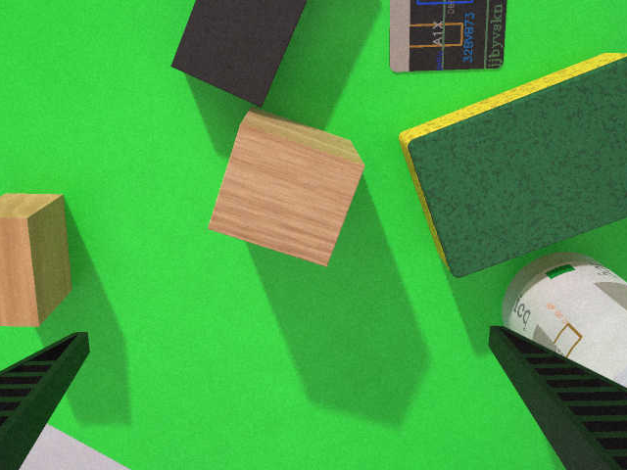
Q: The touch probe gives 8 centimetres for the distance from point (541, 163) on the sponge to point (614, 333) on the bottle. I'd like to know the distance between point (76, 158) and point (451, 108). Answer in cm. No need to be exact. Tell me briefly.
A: I get 18 centimetres.
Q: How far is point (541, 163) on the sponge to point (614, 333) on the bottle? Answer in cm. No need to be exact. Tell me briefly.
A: From what you told me, 8 centimetres.
